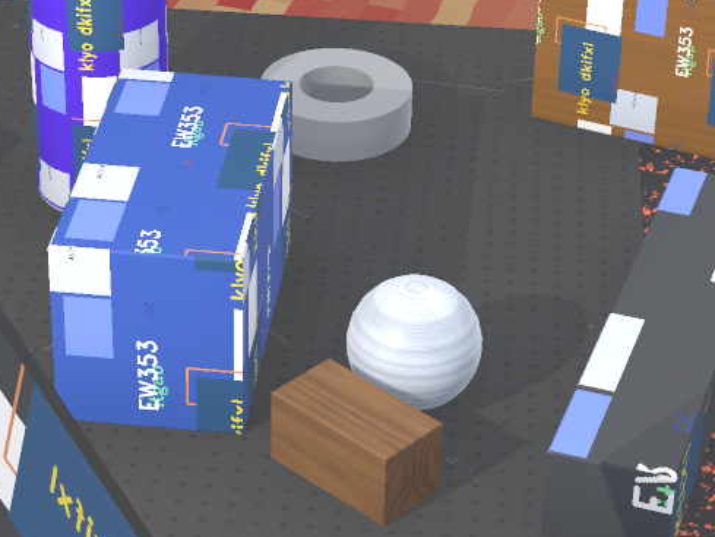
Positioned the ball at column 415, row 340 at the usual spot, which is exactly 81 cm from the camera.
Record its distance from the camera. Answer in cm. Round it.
81 cm, going by the figure you gave.

